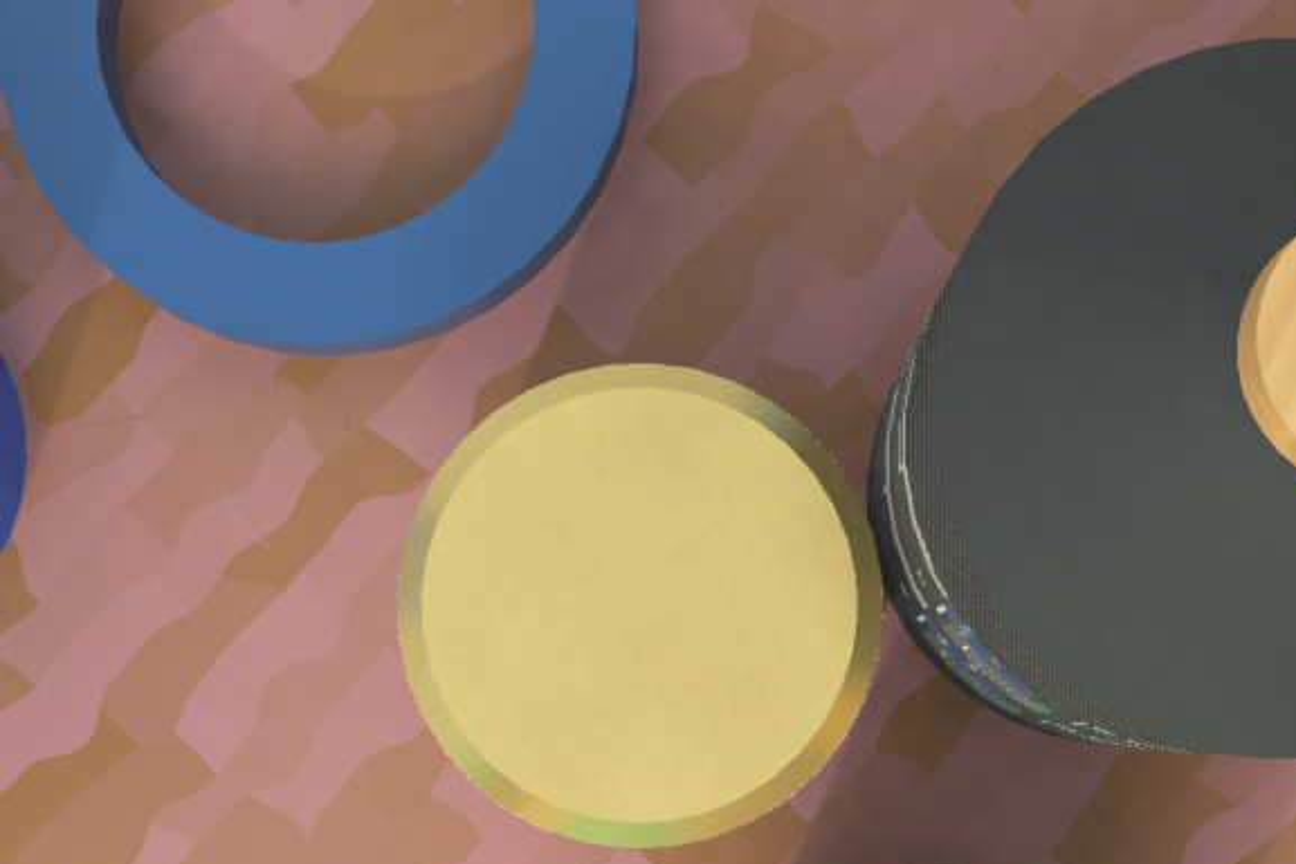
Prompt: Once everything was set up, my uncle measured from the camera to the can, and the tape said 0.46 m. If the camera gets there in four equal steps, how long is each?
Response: 0.115 m.

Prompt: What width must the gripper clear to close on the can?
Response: ~0.055 m.

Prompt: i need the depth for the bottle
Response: ~0.334 m.

